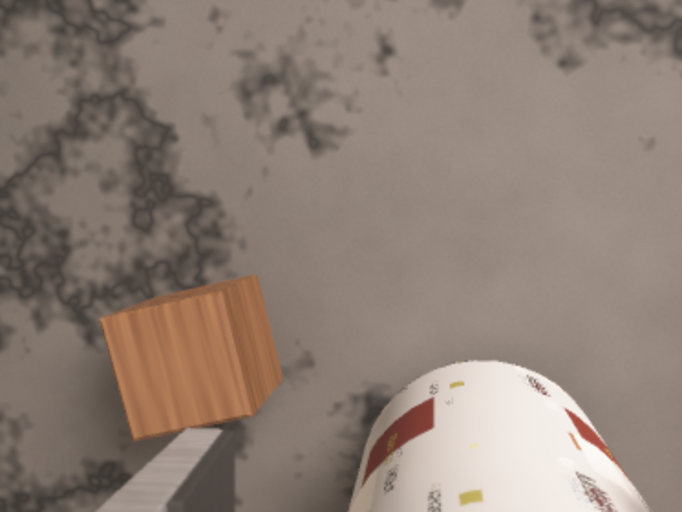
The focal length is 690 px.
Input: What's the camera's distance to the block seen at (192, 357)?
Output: 18.2 centimeters
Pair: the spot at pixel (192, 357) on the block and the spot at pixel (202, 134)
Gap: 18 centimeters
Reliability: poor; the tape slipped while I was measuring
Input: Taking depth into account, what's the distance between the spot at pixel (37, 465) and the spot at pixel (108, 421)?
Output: 2.9 centimeters
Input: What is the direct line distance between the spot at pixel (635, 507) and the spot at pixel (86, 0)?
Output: 20.2 centimeters
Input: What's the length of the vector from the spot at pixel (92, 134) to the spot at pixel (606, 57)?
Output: 15.7 centimeters
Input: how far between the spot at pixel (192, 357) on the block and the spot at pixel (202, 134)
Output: 7.2 centimeters
